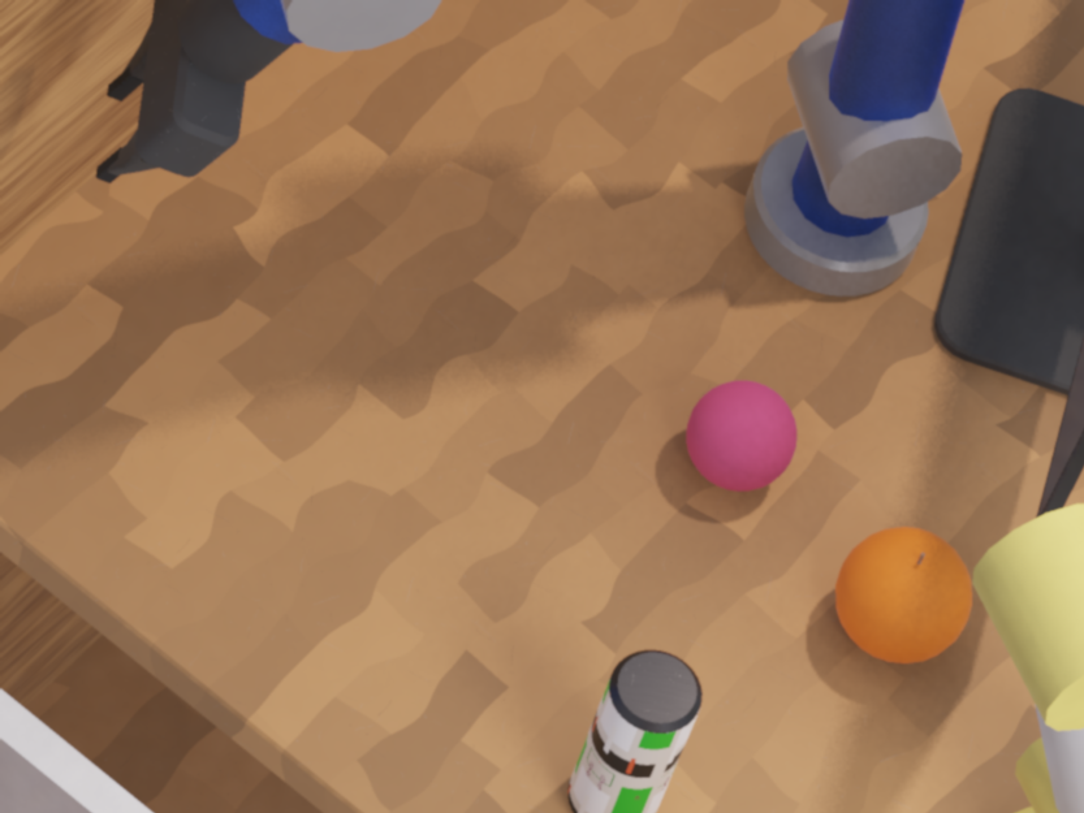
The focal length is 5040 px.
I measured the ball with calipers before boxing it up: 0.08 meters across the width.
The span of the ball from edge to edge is 0.08 meters.
